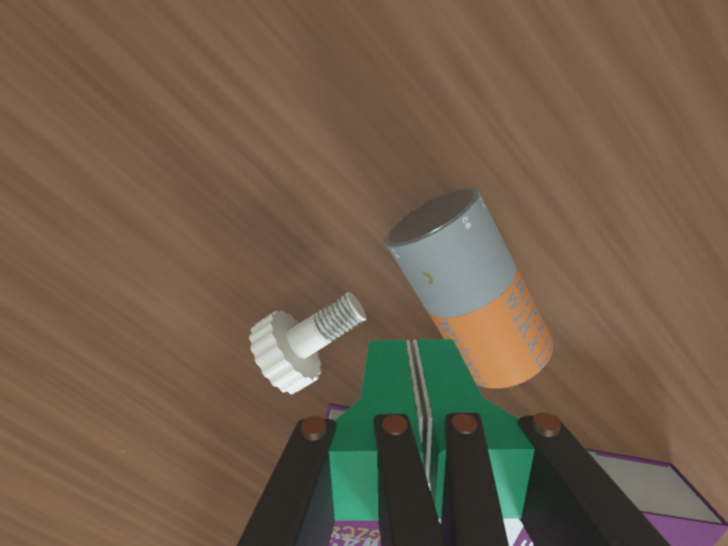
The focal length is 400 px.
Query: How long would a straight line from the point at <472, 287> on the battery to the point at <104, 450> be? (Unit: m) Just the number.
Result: 0.175
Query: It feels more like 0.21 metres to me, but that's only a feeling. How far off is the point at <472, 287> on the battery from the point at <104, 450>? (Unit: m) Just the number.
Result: 0.175
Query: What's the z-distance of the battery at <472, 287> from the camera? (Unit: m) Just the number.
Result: 0.117
